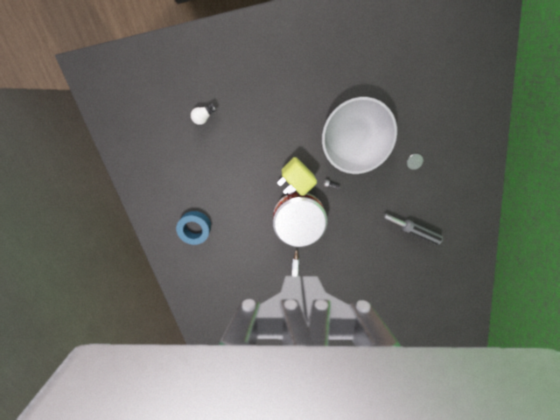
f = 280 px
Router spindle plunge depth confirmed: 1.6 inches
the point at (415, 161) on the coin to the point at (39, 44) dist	57.2 inches
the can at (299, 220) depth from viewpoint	17 inches
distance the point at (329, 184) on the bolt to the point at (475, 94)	9.5 inches
